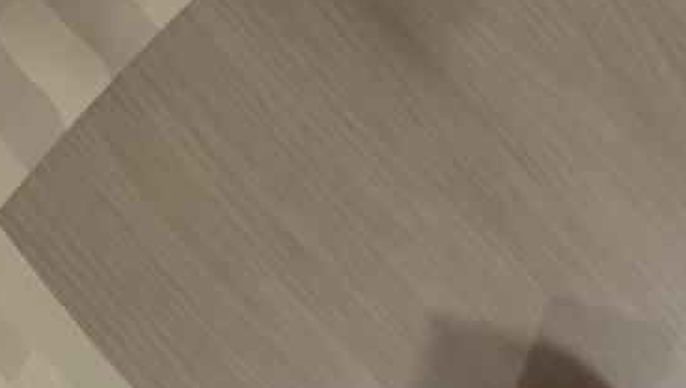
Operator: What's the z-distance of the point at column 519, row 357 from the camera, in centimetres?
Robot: 24.4 cm from the camera.
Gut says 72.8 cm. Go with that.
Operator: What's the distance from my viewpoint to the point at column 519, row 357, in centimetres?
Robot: The point at column 519, row 357 sits about 24.4 cm away.
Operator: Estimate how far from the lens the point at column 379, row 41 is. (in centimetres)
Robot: About 24 cm.
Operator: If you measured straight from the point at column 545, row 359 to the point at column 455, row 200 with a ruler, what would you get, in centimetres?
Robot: 6.1 cm
